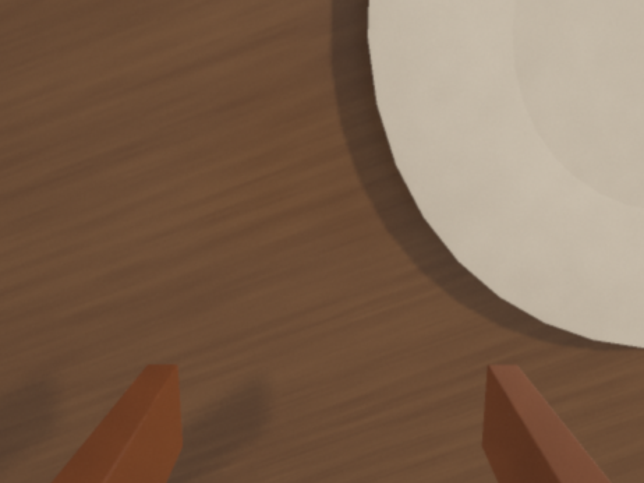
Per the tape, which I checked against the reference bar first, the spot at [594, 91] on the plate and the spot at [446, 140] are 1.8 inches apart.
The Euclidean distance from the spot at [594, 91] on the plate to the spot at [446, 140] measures 1.8 inches.
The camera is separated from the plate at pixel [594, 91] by 5.2 inches.
